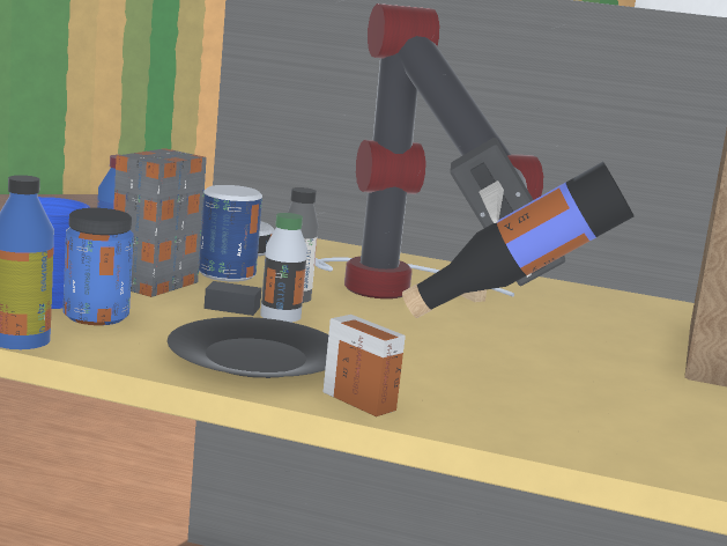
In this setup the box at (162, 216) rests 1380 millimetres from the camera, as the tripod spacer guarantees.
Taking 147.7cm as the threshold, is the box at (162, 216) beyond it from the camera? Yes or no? No
